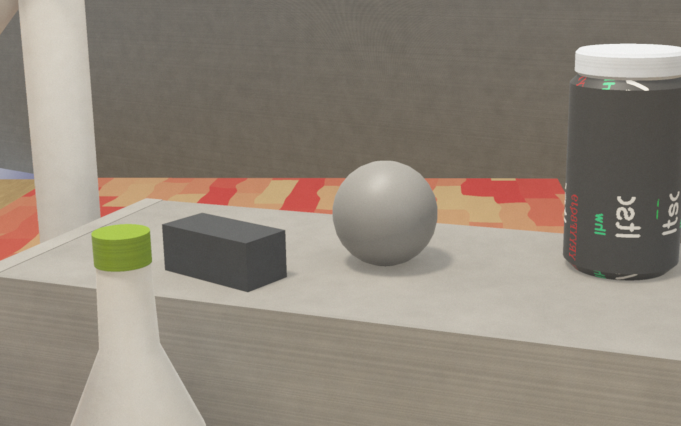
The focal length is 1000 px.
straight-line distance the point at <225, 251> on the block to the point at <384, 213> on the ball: 9.8 cm
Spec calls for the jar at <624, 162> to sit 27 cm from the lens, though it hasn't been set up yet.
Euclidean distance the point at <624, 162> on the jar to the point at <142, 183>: 151.3 cm
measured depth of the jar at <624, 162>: 57.6 cm
